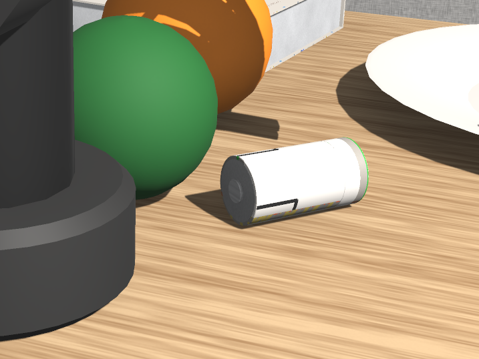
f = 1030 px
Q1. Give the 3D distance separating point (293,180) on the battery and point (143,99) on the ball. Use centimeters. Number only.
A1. 6.2

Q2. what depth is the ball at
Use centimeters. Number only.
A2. 35.5

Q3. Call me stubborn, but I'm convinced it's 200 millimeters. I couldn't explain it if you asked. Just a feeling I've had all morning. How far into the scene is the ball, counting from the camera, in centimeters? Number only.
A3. 35.5

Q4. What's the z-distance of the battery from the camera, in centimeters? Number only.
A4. 37.1

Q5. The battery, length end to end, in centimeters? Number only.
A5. 5.6

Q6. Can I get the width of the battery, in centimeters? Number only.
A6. 2.5

